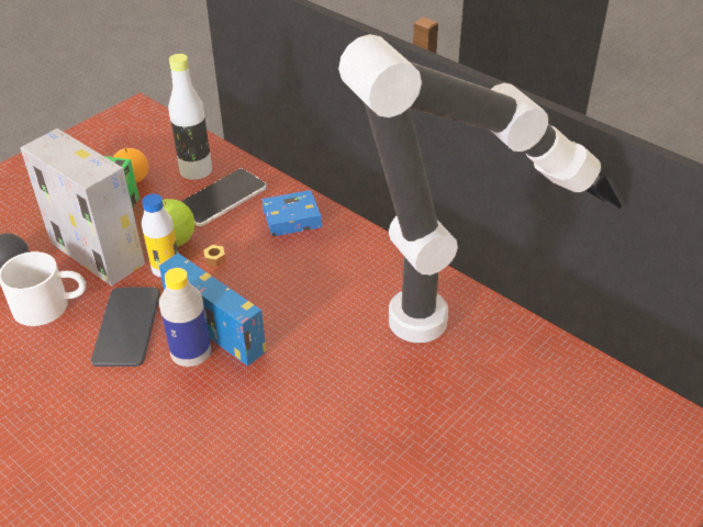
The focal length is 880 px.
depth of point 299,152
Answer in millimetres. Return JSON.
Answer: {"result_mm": 1913}
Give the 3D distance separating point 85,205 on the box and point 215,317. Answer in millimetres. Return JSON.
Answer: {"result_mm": 260}
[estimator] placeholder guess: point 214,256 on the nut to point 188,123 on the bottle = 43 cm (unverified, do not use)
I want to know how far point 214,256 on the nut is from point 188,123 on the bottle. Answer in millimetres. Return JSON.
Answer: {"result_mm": 259}
